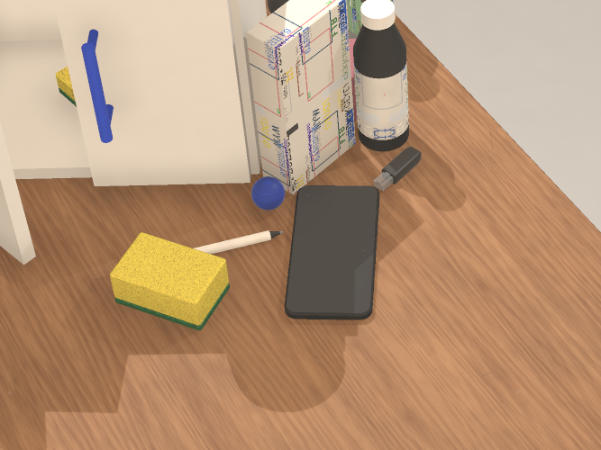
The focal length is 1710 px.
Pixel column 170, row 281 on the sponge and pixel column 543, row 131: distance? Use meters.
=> 1.52 metres.
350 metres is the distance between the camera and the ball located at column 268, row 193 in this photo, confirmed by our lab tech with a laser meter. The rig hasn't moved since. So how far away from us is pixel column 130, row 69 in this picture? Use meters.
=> 1.49 metres.
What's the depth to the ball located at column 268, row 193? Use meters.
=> I think there's been a mix-up: it looks like 1.54 metres, not 350 metres.
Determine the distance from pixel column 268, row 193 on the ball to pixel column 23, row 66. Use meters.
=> 0.33 metres.
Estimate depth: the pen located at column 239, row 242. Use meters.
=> 1.53 metres.
